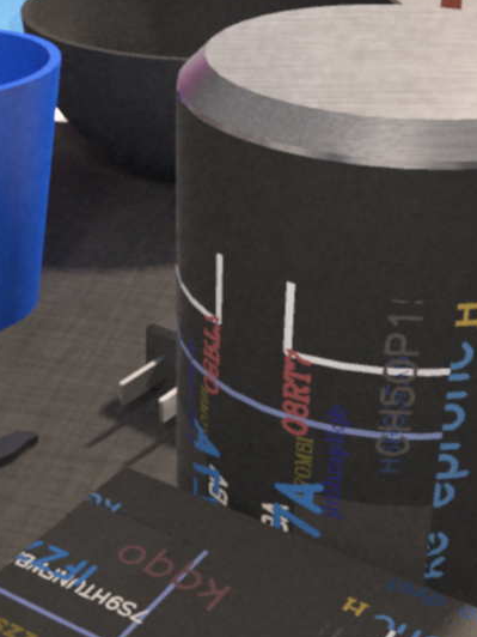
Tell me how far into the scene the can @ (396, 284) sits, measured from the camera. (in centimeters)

It's 15.6 cm away.

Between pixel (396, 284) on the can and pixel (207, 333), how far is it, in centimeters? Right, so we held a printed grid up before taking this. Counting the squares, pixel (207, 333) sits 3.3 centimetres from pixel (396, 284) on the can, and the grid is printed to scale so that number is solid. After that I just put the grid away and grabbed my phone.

It comes to 3.3 cm.

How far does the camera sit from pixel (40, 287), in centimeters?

37.2 cm from the camera.

